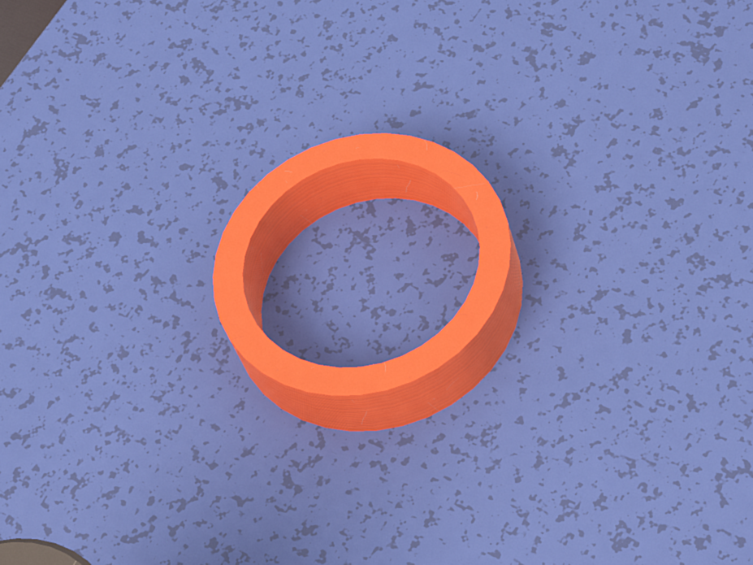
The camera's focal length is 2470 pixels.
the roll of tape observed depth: 0.8 m
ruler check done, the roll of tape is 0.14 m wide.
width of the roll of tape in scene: 0.14 m
